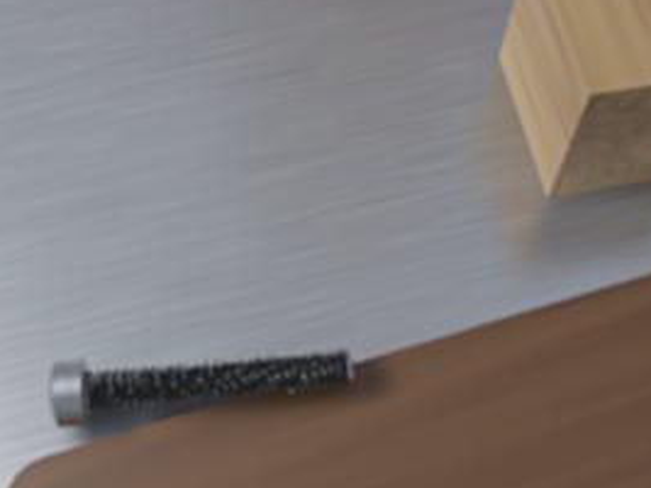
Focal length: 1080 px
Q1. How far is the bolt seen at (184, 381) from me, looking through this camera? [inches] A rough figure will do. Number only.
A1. 8

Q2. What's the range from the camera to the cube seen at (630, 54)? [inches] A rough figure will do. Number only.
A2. 8

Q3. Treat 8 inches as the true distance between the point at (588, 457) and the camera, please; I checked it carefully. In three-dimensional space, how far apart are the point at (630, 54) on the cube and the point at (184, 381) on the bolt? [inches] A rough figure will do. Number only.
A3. 4

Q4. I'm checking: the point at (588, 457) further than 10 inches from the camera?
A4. no

